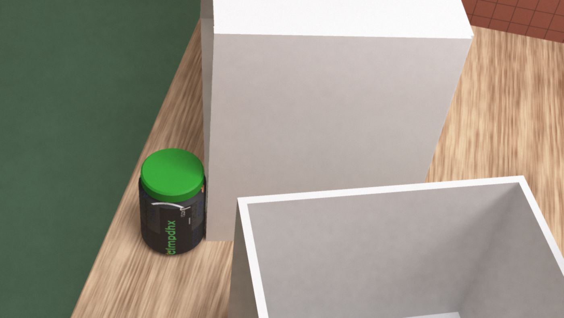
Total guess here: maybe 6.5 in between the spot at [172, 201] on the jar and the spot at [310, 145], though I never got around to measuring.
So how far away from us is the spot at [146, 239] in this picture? ~35.7 in
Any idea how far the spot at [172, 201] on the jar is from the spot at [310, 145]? ~6 in
